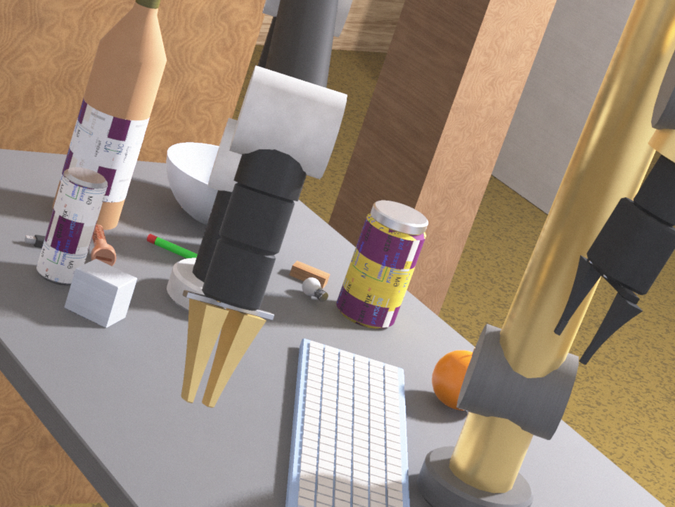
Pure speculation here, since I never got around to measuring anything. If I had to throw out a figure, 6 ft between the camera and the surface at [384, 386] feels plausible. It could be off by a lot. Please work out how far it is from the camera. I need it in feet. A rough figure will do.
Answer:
The depth is 7 ft.
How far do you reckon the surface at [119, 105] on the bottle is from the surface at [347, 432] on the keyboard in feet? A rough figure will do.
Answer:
Just about 2 ft.
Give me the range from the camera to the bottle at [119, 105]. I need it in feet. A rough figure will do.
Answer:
Maybe 7 ft.
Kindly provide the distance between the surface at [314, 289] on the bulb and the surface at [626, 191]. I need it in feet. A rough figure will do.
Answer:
Straight line: 2 ft.
